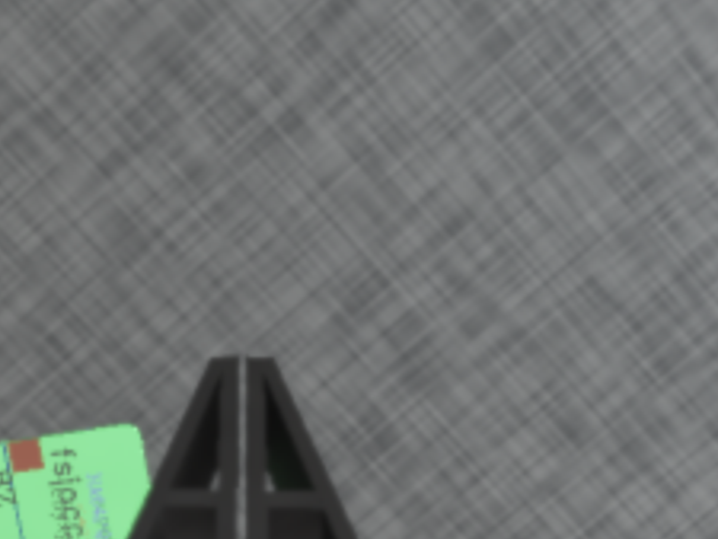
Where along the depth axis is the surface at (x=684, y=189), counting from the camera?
22.5 cm
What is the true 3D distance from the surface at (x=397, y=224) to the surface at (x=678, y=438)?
8.2 cm
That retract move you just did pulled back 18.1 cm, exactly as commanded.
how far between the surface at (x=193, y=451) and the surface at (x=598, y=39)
13.6 cm
